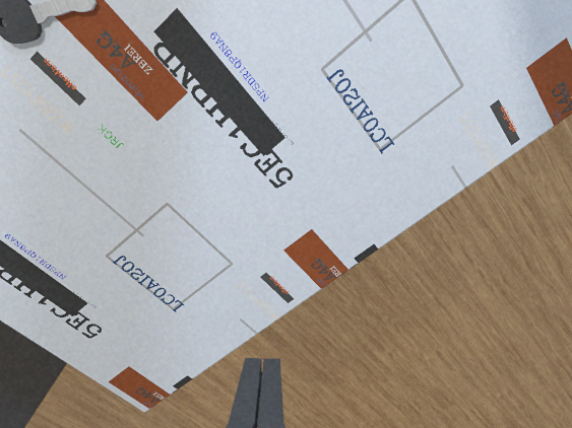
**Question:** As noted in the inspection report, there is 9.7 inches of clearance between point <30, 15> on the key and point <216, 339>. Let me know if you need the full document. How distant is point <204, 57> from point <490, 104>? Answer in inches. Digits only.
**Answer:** 7.1

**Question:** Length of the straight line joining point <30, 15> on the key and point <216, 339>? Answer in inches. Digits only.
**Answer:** 9.7

